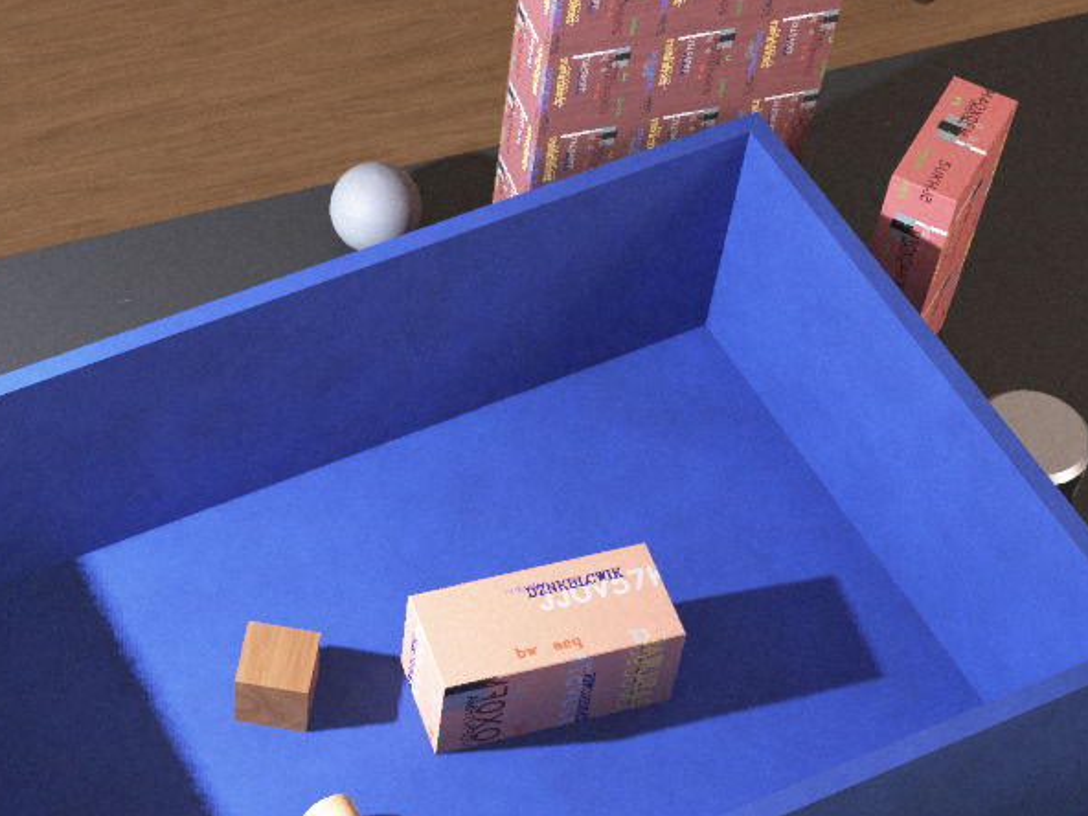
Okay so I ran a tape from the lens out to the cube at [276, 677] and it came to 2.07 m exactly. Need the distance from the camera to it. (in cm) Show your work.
Distance ≈ 207.0 cm (as stated)
There's nothing to calculate: the depth is 207.0 cm.
